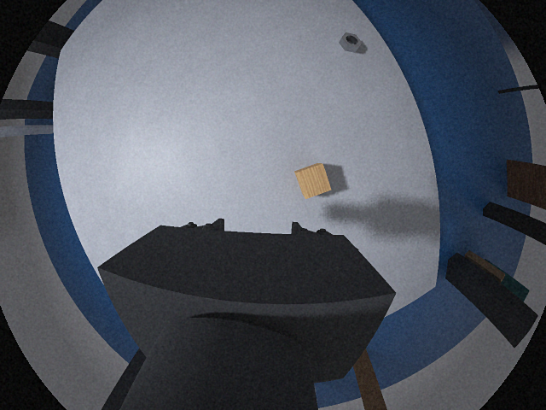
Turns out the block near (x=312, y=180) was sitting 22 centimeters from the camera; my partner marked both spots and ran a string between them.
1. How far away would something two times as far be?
44 centimeters
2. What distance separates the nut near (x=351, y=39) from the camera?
~19 centimeters
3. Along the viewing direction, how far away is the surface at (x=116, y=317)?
~134 centimeters
